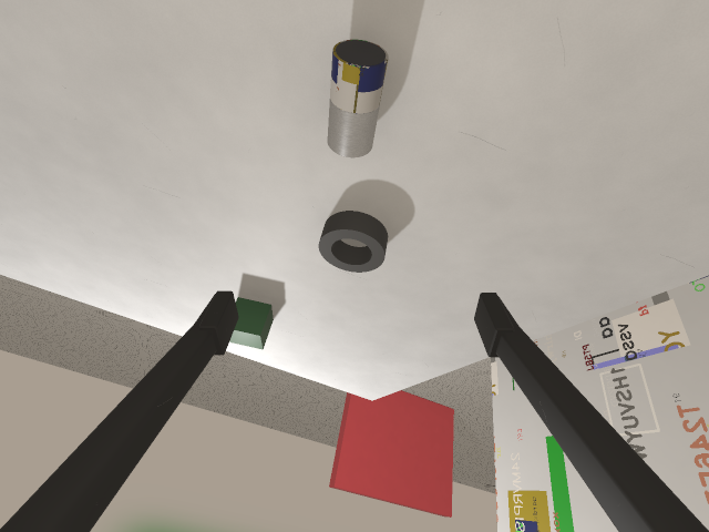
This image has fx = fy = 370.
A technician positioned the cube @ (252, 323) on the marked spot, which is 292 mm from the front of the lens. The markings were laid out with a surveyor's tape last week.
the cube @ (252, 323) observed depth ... 292 mm
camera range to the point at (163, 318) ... 371 mm
